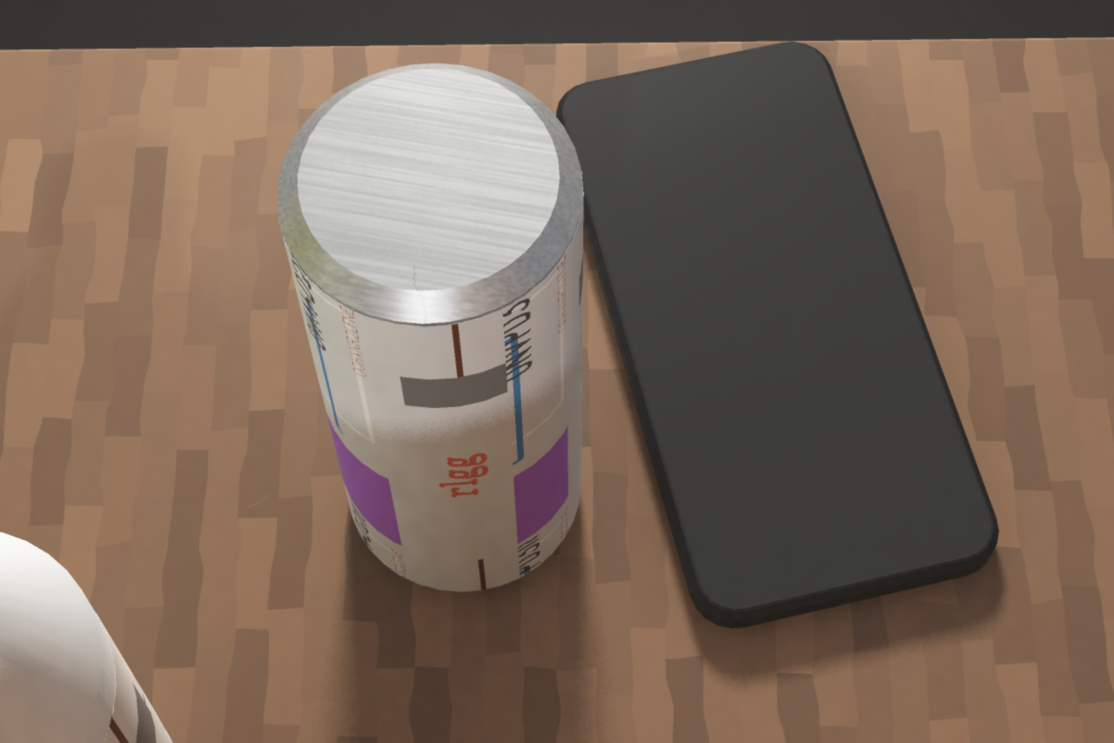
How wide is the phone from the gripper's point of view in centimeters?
around 7.1 cm
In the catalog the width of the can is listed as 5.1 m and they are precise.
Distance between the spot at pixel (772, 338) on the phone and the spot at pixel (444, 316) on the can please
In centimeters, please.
around 15.3 cm
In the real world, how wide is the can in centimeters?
That 5.1 m doesn't fit this picture. I'd estimate 5.1 cm.
